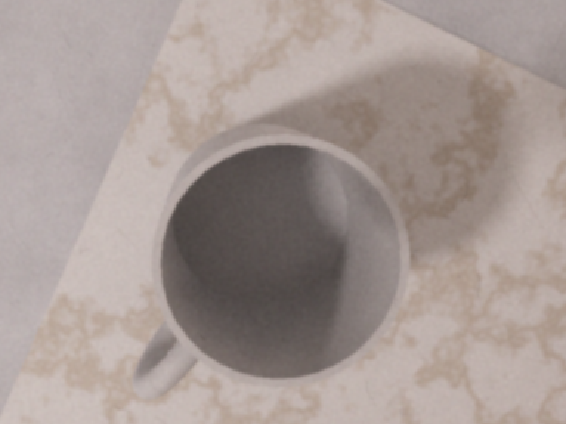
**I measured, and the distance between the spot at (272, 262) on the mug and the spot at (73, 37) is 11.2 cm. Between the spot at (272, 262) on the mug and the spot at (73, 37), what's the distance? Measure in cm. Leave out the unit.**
11.2

